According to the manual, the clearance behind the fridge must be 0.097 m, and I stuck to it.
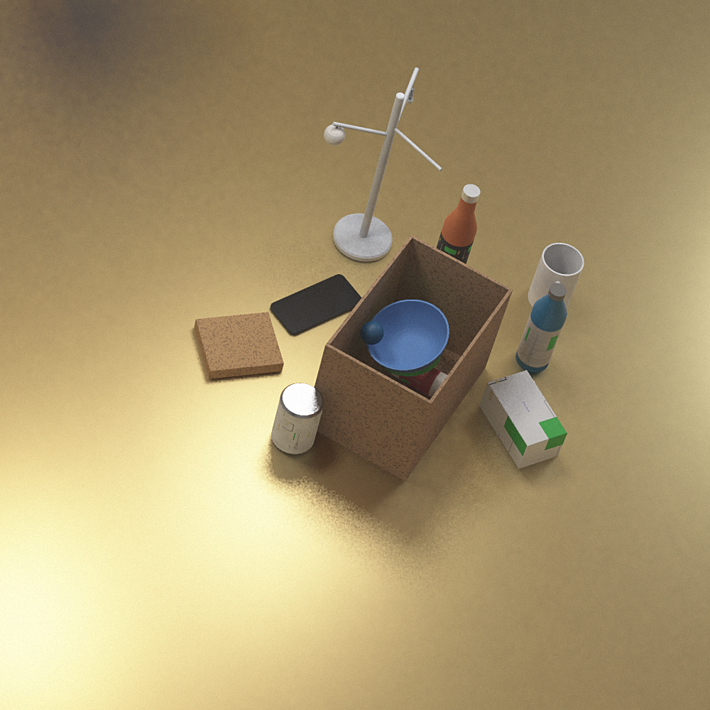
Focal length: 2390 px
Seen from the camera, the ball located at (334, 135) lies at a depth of 4.1 m.
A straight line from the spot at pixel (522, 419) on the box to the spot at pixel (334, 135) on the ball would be 0.6 m long.
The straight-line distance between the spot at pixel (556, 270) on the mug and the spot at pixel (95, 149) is 0.9 m.
